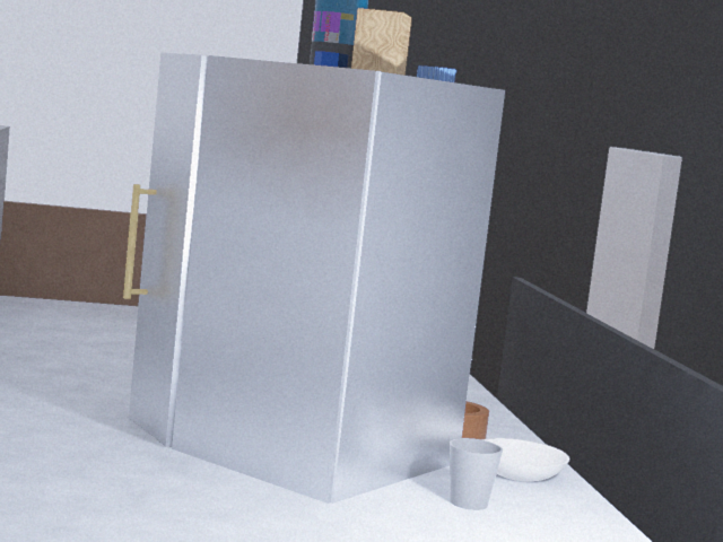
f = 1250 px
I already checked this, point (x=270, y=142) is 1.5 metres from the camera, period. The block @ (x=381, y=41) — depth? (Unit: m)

1.5 metres.

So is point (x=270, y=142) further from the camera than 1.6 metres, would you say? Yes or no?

No.

